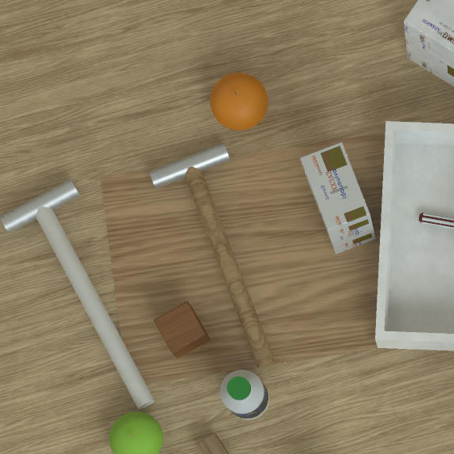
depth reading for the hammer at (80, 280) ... 2.7 meters
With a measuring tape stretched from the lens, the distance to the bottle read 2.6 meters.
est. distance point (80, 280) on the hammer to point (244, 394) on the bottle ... 0.3 meters
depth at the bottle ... 2.6 meters
